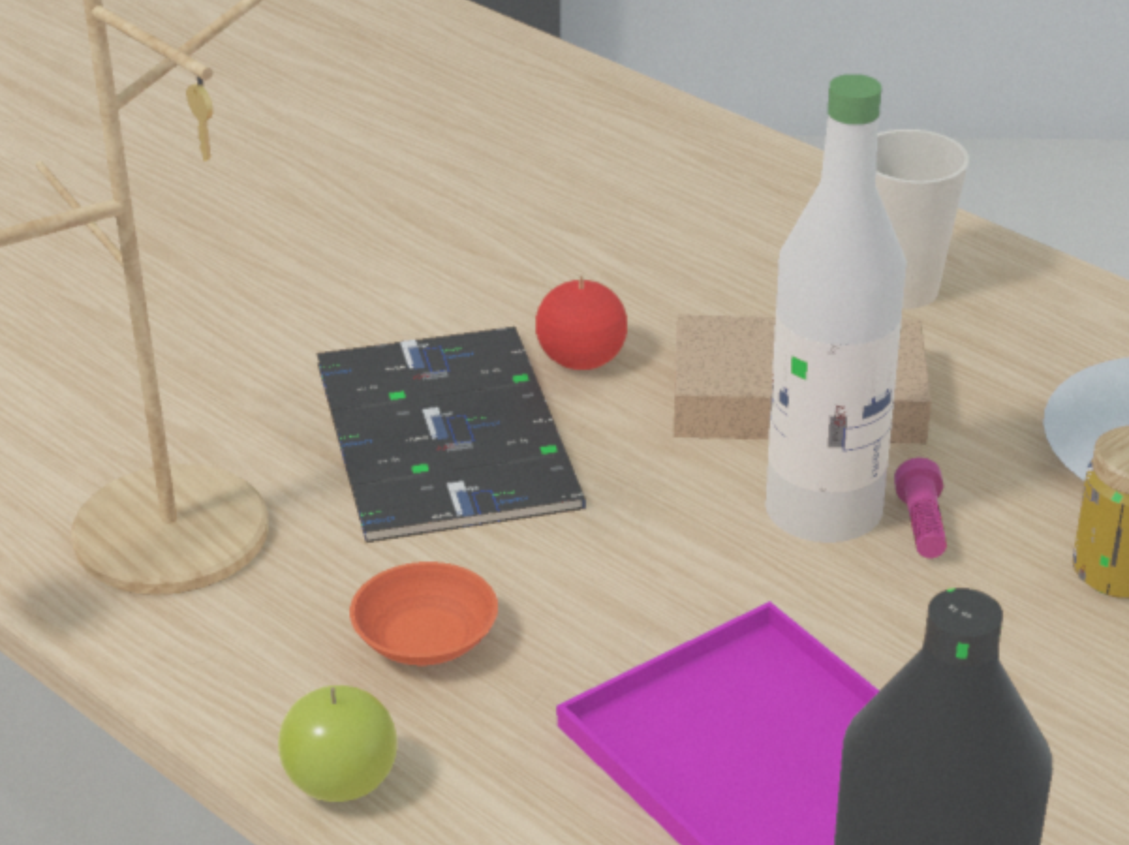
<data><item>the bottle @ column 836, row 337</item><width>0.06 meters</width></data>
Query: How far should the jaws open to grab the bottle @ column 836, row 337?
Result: 0.06 meters.
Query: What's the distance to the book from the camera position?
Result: Approx. 1.22 meters.
